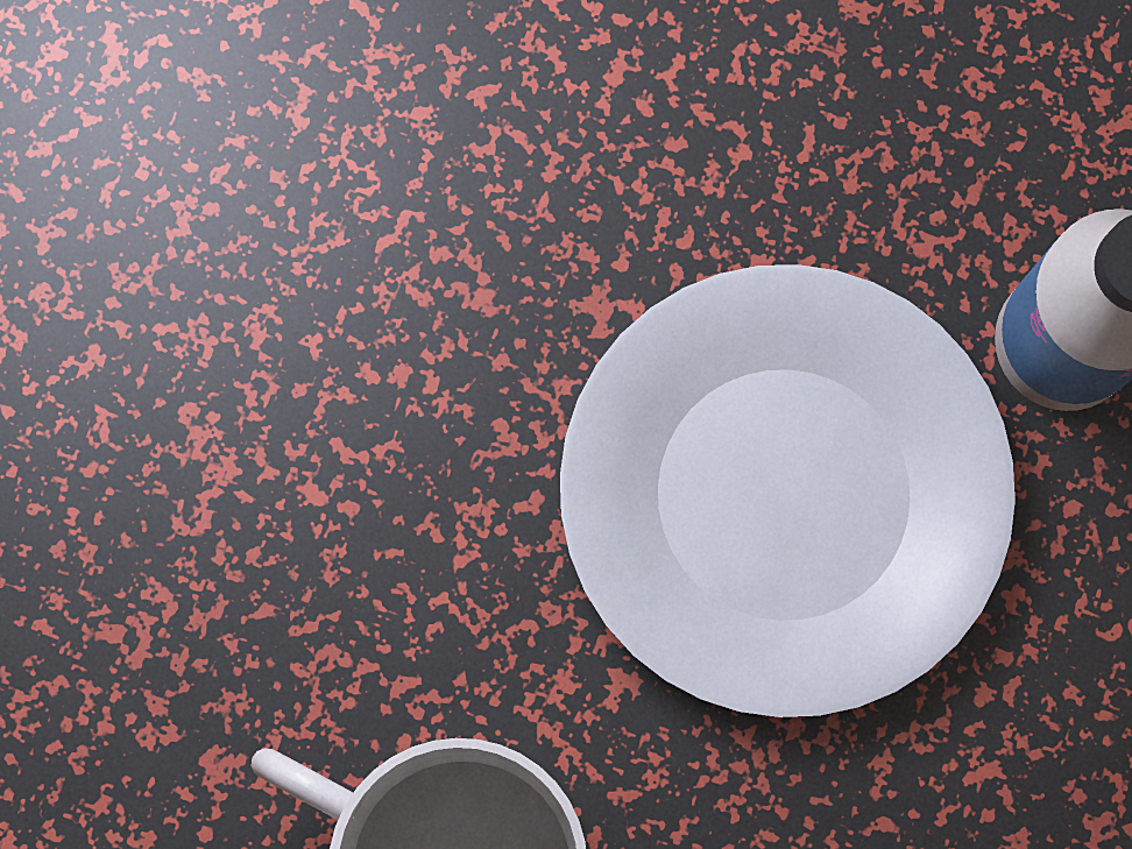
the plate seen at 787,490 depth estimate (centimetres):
101
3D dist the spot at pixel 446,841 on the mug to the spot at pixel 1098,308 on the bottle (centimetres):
29
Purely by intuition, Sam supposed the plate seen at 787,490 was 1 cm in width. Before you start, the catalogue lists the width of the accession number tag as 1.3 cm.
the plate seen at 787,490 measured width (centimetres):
16
